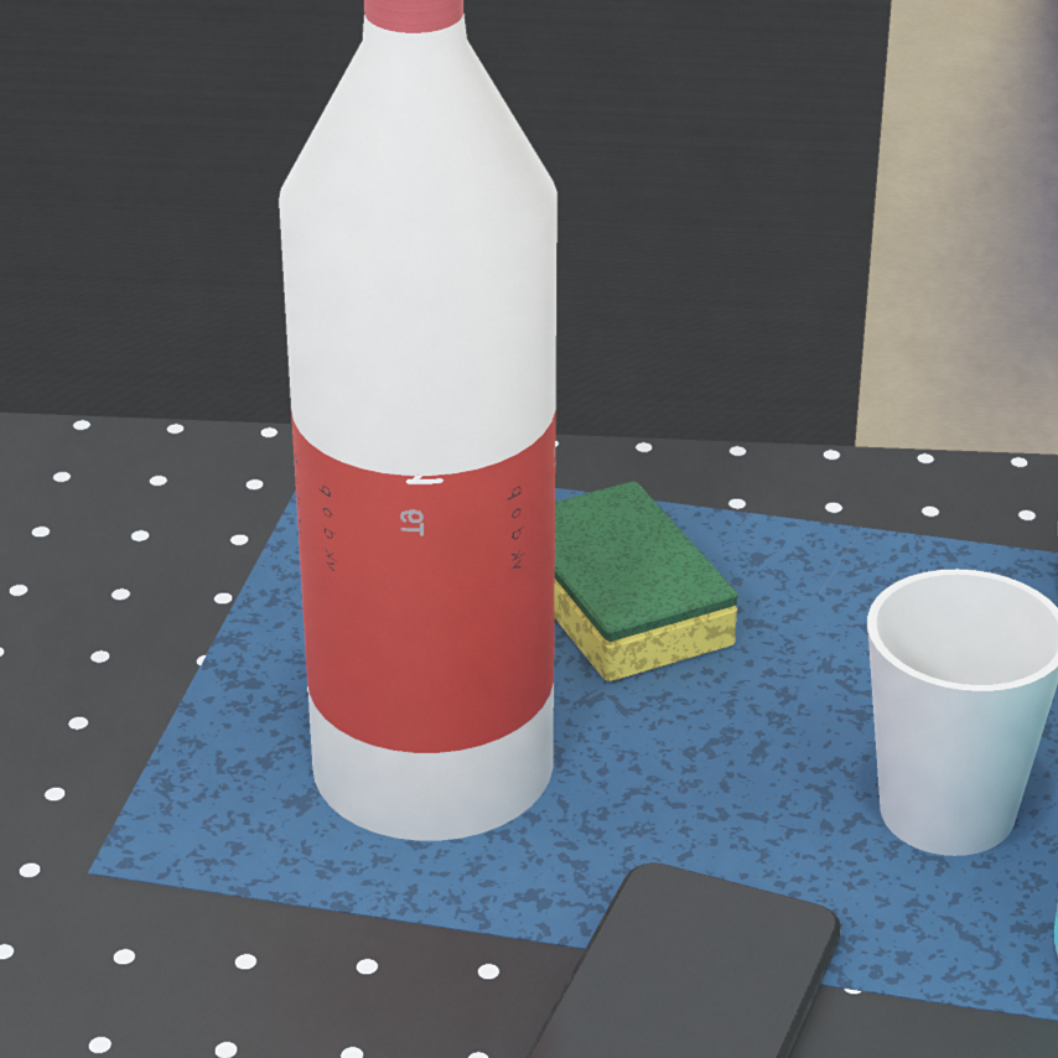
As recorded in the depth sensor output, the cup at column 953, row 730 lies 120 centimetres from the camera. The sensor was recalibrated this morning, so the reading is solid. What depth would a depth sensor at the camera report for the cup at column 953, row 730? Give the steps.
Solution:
Depth = 120.0 cm (from the question)
So the depth is 120.0 cm.
